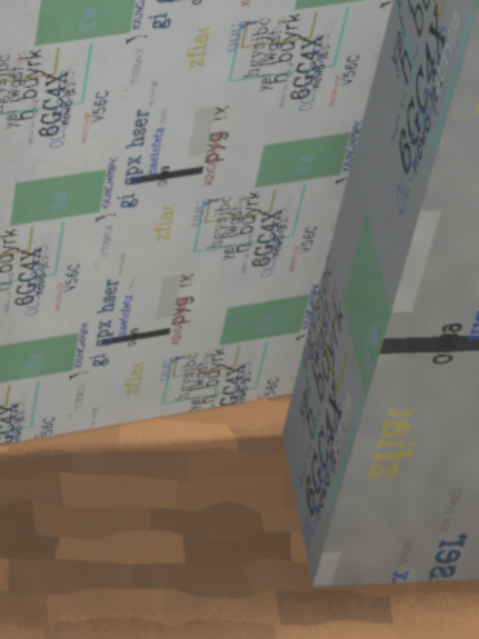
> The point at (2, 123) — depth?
0.764m
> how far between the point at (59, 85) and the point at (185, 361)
0.131m
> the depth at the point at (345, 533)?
0.838m
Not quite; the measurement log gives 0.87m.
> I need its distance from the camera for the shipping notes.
0.87m
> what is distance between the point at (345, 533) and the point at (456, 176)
0.149m
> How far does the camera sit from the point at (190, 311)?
0.882m
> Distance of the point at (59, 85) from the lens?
0.788m
